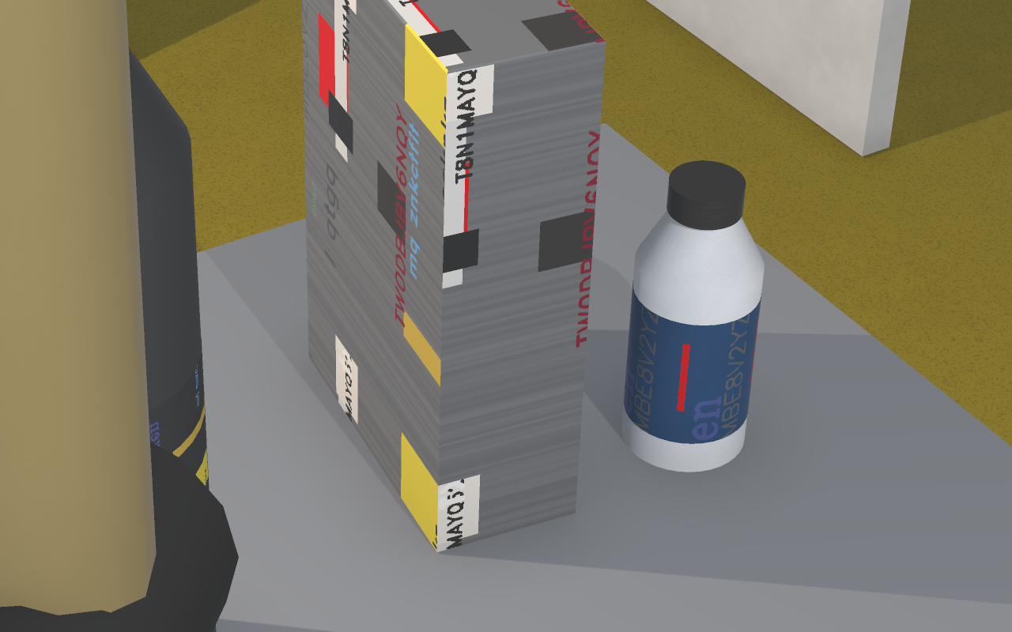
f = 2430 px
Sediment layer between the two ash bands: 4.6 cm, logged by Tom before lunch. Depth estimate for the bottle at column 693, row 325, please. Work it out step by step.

Physical span ≈ 13.2 cm
Endpoints: (680, 471), (709, 160)
Apparent span = √((709 - 680)² + (471 - 160)²) = 312 px
Depth = focal length × physical span / apparent span = 2430 × 13.2 / 312 = 102.8 cm
